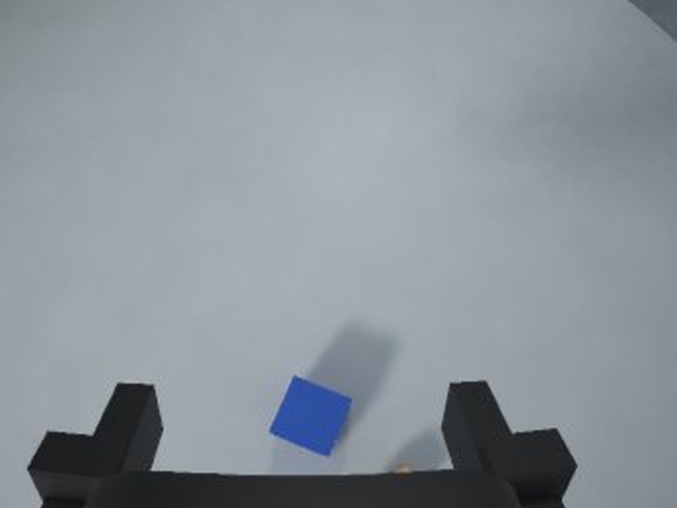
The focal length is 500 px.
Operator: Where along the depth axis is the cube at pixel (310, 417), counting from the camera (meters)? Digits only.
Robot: 0.29
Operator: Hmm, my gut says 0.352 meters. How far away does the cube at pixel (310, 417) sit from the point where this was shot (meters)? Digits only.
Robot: 0.29
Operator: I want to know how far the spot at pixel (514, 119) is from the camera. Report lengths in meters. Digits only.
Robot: 0.43
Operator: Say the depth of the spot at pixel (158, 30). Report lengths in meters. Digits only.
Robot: 0.486
